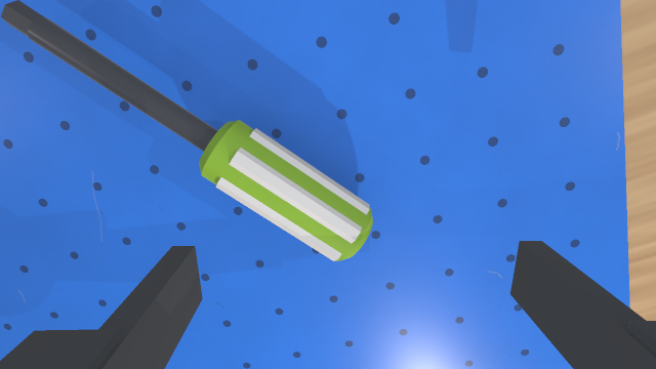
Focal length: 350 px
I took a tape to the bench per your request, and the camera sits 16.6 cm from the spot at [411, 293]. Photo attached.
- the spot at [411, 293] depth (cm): 16.6
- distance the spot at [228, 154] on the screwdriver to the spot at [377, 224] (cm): 7.3
